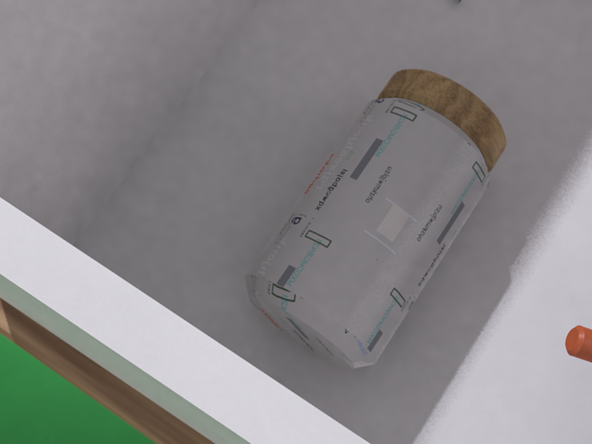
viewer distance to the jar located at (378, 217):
36.6 cm
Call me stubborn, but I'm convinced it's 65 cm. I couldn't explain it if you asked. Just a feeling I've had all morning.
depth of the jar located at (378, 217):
36.6 cm
